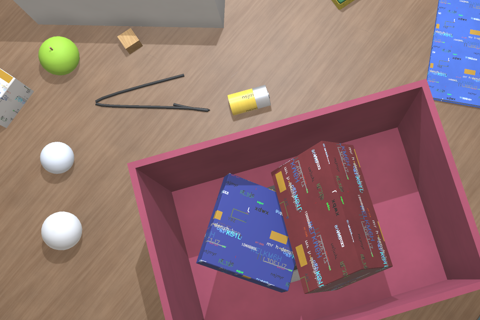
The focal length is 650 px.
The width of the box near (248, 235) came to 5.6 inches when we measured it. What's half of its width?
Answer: 2.8 inches
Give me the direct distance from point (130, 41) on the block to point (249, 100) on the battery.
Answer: 10.5 inches
